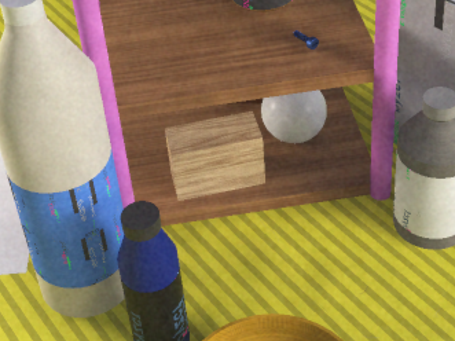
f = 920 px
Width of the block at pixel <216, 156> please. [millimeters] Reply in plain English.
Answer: 88 millimeters or so.
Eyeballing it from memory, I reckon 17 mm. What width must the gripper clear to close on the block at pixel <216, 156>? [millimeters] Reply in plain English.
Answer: Somewhere near 88 millimeters.
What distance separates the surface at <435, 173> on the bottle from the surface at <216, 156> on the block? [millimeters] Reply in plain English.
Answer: The distance is about 205 millimeters.
